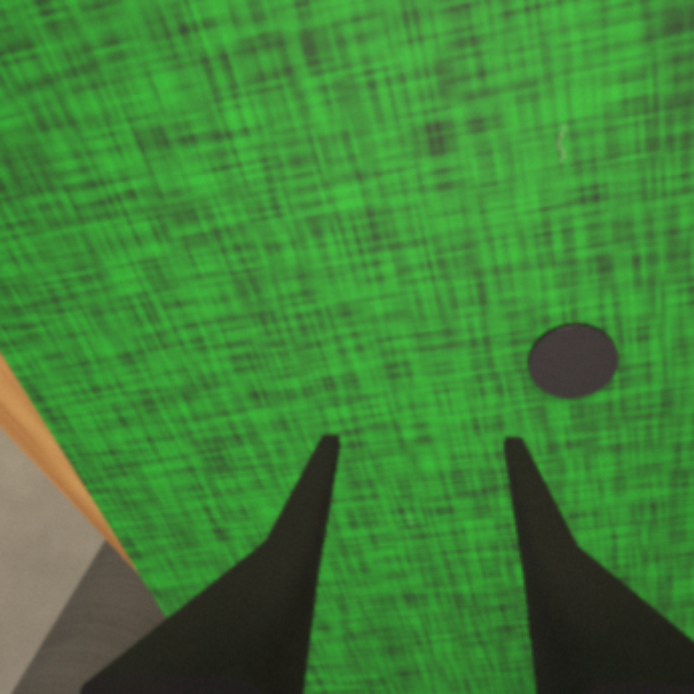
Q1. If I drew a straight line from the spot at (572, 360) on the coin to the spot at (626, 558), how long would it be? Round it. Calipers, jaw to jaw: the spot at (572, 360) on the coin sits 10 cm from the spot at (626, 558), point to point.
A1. 10 cm

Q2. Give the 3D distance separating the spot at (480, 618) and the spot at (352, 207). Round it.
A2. ~19 cm

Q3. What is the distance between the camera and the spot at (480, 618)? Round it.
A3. ~26 cm

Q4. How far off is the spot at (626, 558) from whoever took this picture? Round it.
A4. ~23 cm

